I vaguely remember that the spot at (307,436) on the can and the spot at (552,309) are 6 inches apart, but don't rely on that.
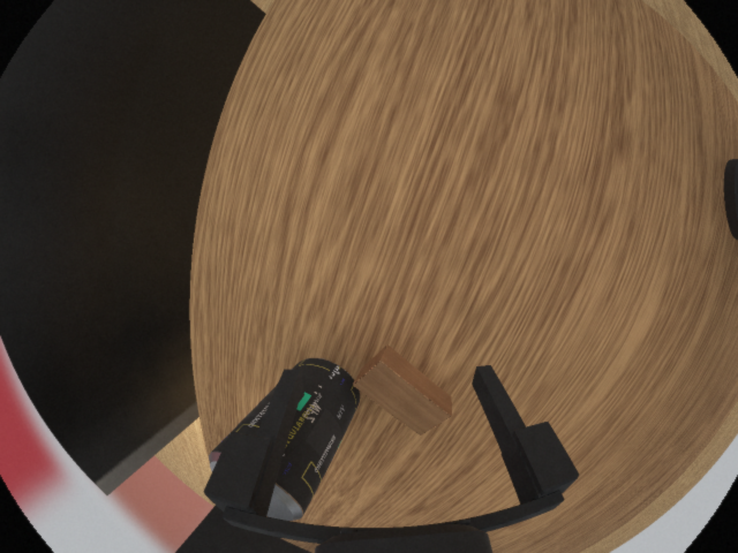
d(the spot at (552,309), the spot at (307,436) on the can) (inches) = 7
